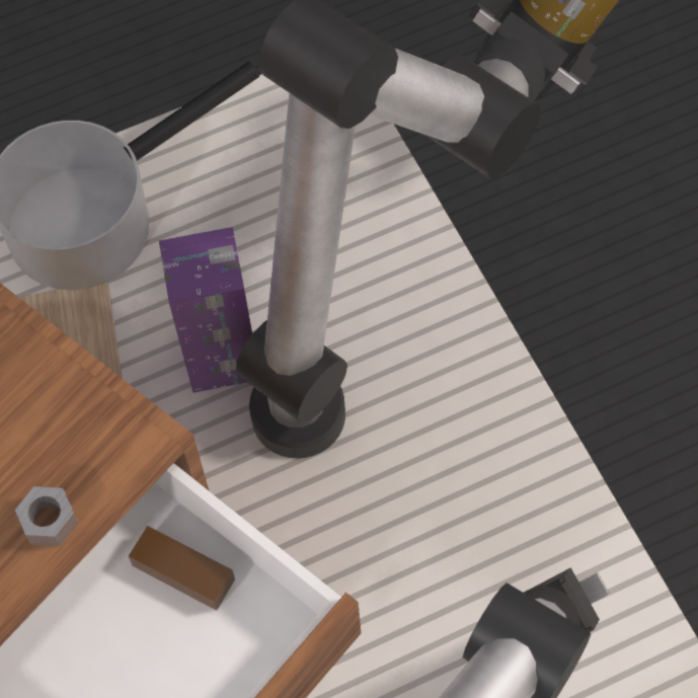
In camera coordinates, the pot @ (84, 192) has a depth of 1.98 metres.
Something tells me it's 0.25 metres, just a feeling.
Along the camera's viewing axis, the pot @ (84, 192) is 1.98 metres out.
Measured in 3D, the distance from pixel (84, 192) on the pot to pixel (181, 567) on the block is 0.75 metres.
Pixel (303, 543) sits 1.78 metres from the camera.
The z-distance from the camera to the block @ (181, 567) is 1.34 metres.
